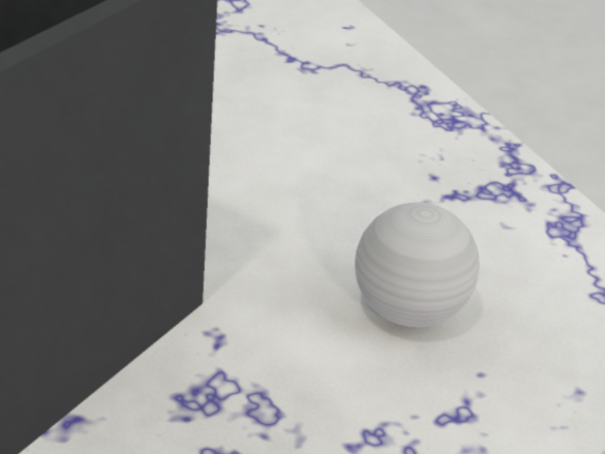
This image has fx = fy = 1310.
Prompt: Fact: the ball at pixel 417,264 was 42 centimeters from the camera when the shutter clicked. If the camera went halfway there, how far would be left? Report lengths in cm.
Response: 21 centimeters

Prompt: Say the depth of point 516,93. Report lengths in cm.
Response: 233.2 centimeters

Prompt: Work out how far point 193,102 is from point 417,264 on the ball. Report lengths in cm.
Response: 8.9 centimeters

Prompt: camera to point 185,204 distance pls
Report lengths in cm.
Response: 41.2 centimeters

